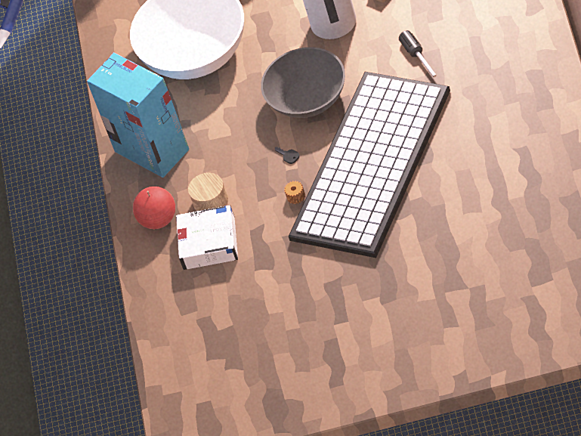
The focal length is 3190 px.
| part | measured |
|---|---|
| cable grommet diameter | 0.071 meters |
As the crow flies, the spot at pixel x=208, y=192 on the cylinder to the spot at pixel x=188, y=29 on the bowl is 0.33 meters.
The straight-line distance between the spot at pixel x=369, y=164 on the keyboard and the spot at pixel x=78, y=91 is 1.55 meters.
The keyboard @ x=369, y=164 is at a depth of 4.45 meters.
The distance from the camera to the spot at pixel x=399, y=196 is 4.41 meters.
